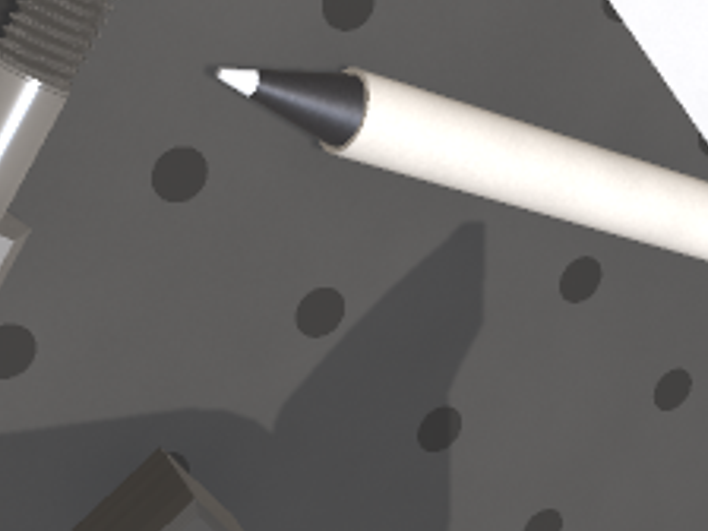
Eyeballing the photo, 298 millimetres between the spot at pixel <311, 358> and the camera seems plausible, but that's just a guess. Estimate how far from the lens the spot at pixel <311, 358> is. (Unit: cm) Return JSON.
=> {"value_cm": 23.5}
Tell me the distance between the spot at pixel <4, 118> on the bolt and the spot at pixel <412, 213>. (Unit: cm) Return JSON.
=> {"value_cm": 7.6}
